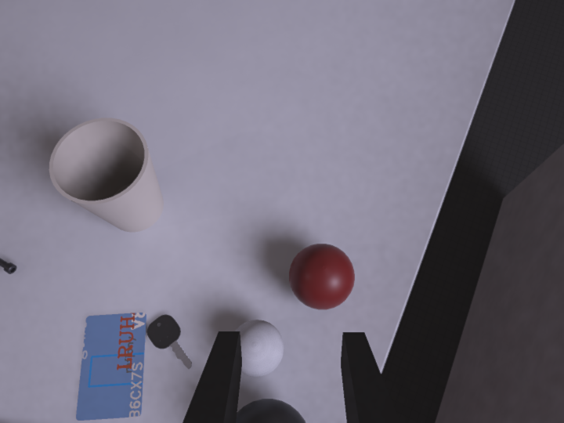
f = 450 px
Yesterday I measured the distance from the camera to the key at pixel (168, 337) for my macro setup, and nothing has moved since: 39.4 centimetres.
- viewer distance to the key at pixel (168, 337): 39.4 centimetres.
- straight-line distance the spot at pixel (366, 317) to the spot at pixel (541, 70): 149.6 centimetres.
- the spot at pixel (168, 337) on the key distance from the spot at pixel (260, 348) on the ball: 9.4 centimetres.
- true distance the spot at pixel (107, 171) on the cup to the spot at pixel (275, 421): 26.6 centimetres.
